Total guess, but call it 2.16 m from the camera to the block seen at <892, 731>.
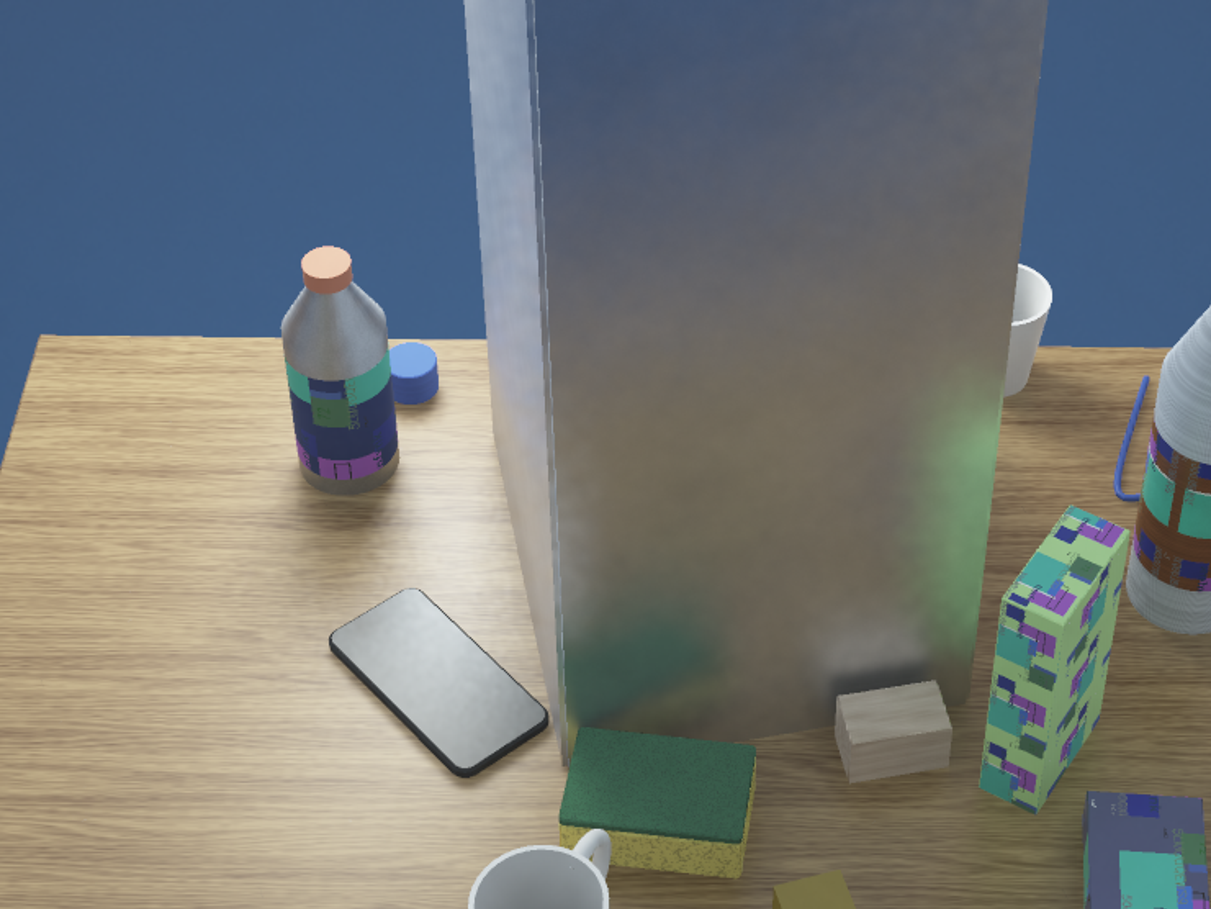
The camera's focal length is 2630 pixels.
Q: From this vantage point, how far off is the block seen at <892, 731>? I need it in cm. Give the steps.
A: Physical span ≈ 6.7 cm
Endpoints: (837, 740), (950, 722)
Span in the image = √((950 − 837)² + (740 − 722)²) = 114 px
Depth = focal length × physical span / span in the image = 2630 × 6.7 / 114 = 154.6 cm
